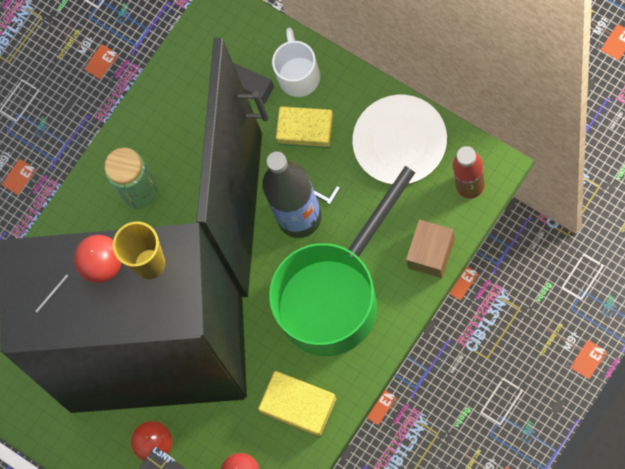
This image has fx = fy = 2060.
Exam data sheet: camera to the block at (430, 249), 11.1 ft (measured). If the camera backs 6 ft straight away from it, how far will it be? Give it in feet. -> 17.1
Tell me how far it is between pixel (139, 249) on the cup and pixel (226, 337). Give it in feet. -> 0.9
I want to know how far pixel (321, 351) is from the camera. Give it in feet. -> 11.1
